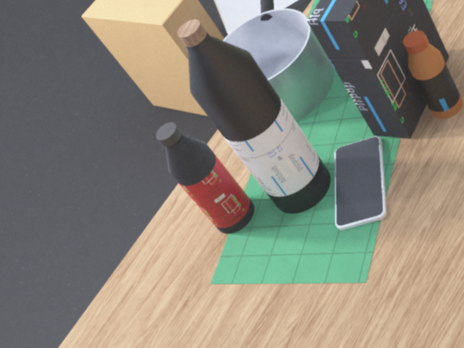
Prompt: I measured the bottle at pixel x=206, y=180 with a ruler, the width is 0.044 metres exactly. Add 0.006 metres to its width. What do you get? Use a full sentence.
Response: That comes to 0.05 metres.

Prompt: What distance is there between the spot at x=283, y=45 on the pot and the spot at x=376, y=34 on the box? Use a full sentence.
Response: In the real scene, the spot at x=283, y=45 on the pot and the spot at x=376, y=34 on the box are separated by 0.247 metres, point to point.

